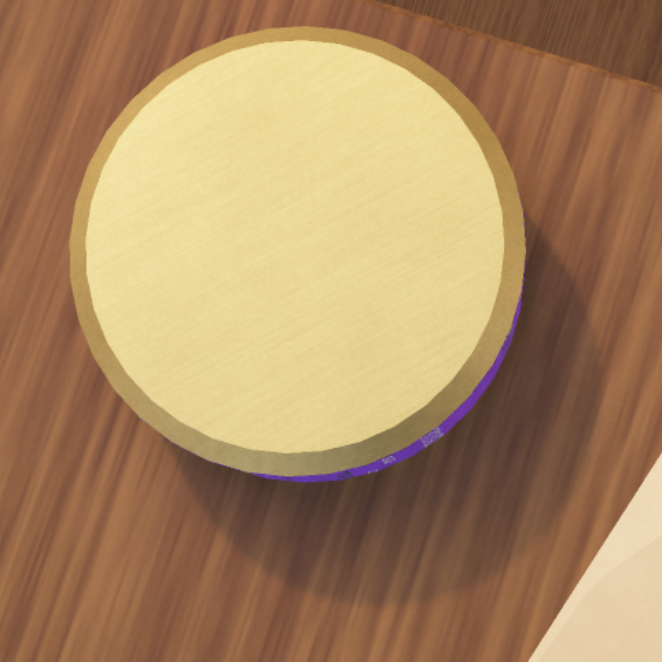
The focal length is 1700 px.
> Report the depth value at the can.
12.3 inches
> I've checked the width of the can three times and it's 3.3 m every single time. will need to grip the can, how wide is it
That 3.3 m doesn't fit this picture. I'd estimate 3.3 inches.
